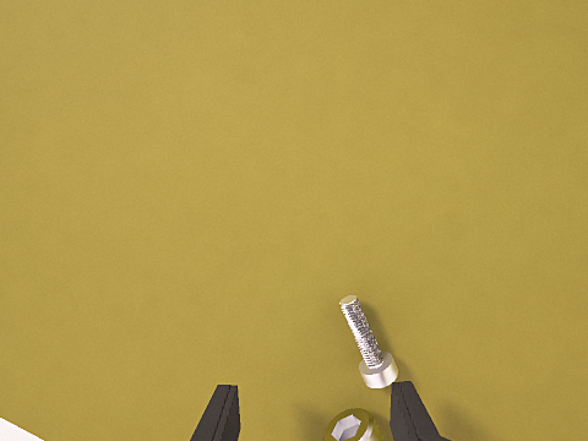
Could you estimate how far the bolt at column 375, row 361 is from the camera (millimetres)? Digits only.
152
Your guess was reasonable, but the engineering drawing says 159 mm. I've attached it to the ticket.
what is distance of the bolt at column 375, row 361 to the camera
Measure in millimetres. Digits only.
159
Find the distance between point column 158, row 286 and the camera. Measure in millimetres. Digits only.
171
